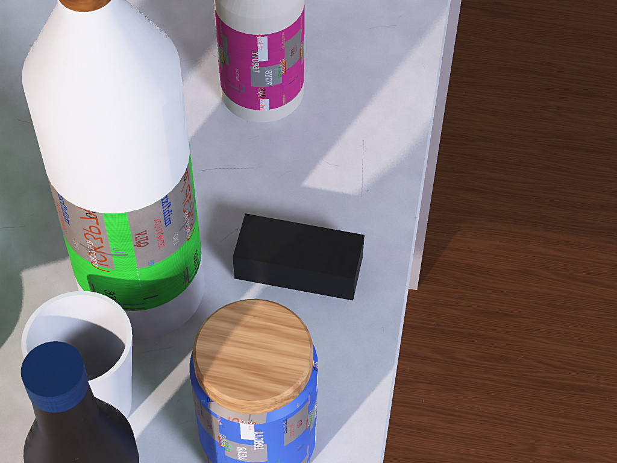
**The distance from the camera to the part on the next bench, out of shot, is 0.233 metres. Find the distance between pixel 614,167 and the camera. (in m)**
Pixel 614,167 sits about 1.866 metres away.

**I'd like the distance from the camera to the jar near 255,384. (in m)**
0.736 metres, roughly.

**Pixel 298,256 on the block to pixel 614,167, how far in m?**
Roughly 1.075 metres.

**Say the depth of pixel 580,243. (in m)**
1.793 metres from the camera.

